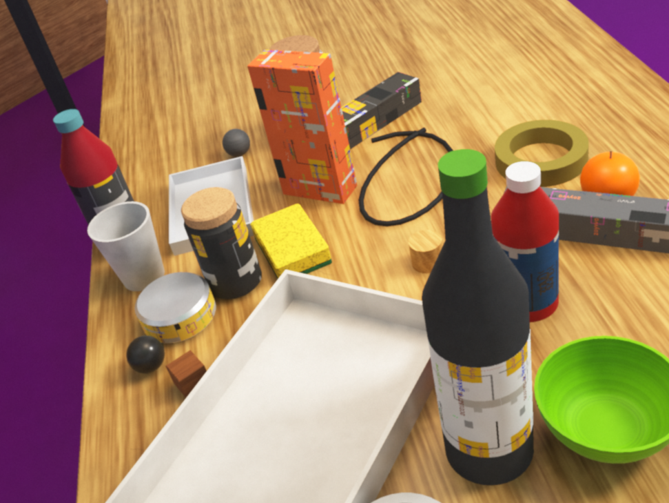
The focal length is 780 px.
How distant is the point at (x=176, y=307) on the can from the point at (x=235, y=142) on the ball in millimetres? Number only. 330
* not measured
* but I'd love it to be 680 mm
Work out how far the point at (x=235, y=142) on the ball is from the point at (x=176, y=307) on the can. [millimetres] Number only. 330
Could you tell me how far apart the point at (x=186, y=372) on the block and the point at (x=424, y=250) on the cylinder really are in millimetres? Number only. 282
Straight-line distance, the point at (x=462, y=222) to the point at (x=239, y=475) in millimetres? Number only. 342
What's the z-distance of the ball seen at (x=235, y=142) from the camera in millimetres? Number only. 1091
